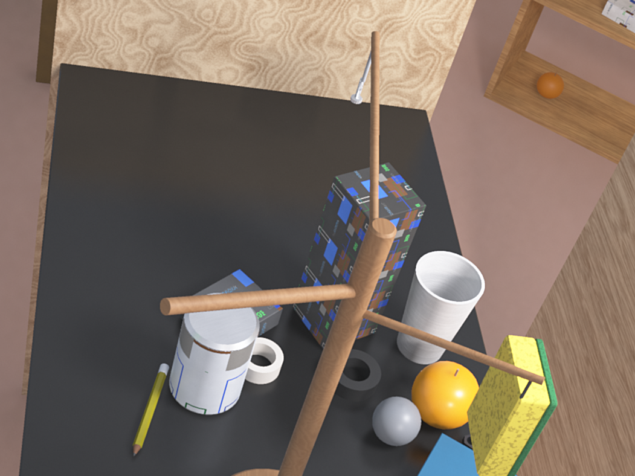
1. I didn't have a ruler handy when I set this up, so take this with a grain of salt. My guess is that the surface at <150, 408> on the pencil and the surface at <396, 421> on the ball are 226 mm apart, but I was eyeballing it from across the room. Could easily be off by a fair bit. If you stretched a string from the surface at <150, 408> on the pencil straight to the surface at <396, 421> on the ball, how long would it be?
247 mm.
